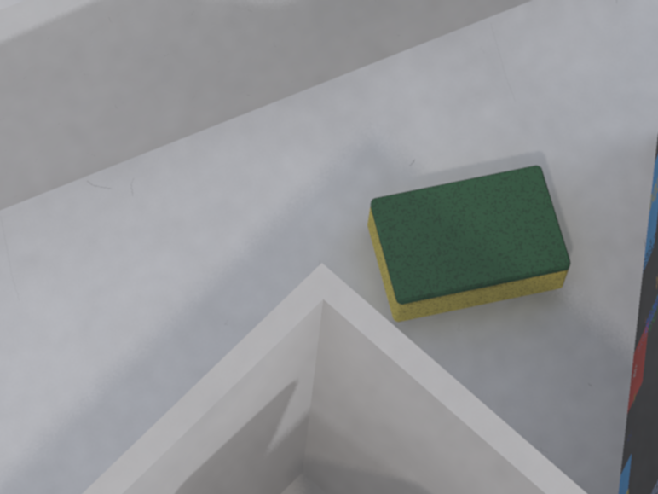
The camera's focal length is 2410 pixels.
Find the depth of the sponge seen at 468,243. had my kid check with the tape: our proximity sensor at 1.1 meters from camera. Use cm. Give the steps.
True size ~ 9.2 cm
Opposite edges: (377, 261), (558, 224)
Apparent size = sqrt((558 - 377)**2 + (261 - 224)**2) = 185 px
Depth = focal length * true size / apparent size = 2410 * 9.2 / 185 = 119.8 cm
